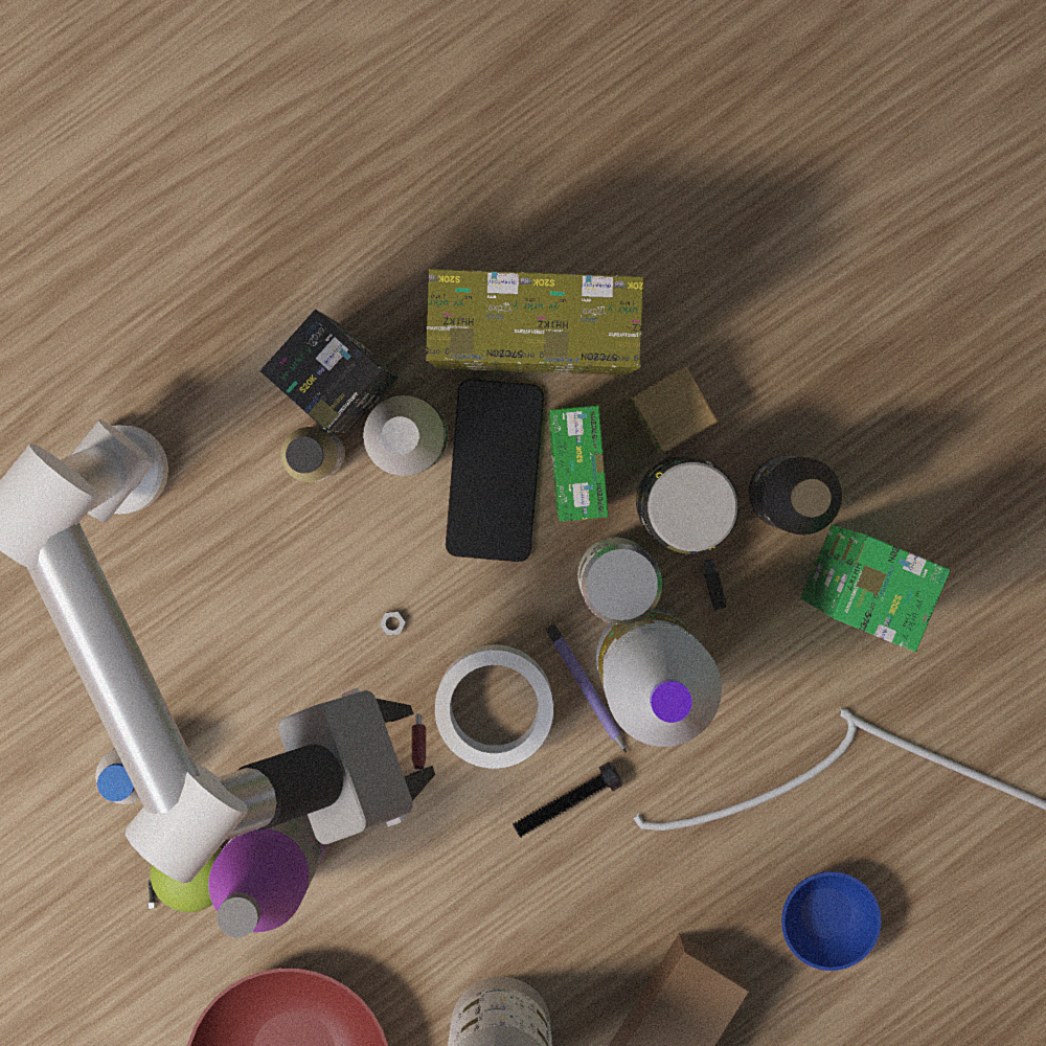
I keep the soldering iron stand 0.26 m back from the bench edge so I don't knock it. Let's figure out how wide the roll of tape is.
0.1 m

